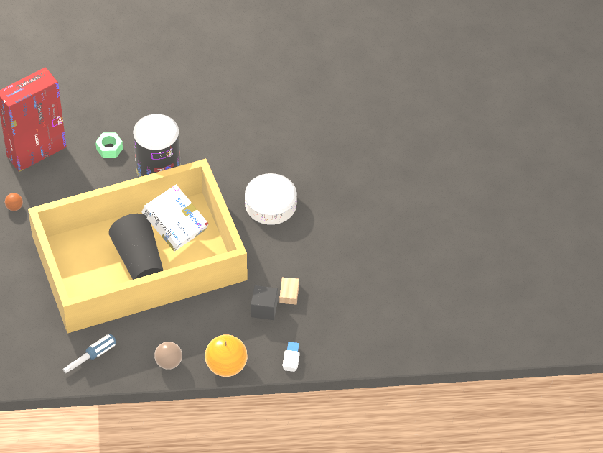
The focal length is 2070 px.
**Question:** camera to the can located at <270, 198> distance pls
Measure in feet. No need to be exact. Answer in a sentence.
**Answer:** It's about 11 ft away.

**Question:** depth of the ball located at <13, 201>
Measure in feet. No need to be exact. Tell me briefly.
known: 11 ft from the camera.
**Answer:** According to the information above, 11 ft.

